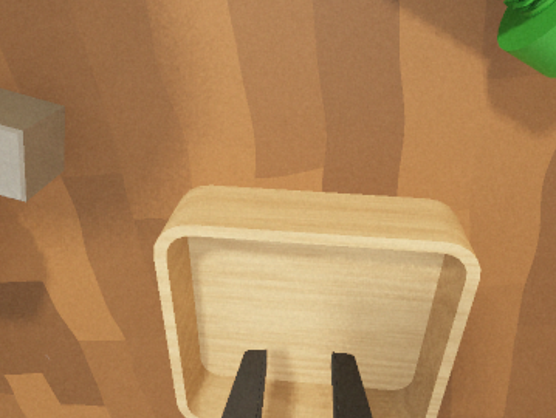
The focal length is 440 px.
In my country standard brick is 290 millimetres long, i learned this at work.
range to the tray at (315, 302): 154 millimetres
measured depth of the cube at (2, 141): 112 millimetres
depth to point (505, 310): 151 millimetres
